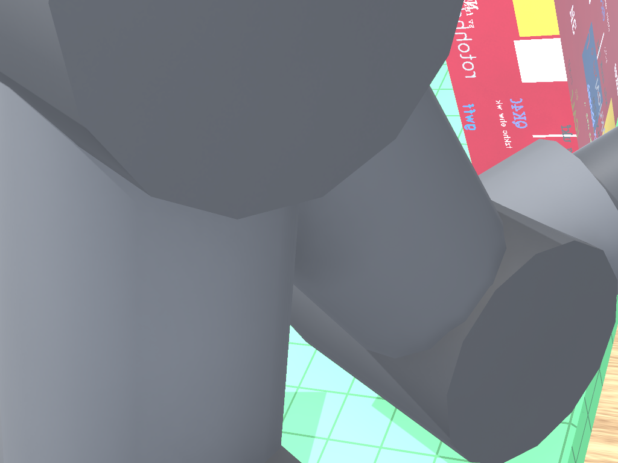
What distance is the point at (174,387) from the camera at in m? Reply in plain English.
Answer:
Its depth is about 0.238 m.
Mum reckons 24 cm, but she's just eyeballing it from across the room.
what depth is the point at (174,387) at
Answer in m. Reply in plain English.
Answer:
I'd say 0.238 m.
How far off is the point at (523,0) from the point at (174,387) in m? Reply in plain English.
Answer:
The distance is about 0.291 m.
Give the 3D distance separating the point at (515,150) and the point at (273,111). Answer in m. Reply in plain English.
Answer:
I'd say 0.342 m.
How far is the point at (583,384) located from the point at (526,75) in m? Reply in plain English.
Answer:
roughly 0.147 m
